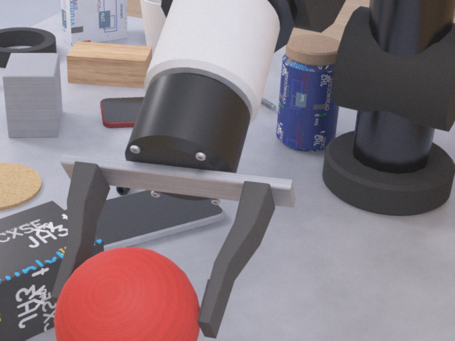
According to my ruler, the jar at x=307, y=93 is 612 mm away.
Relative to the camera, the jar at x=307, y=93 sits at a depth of 612 mm.
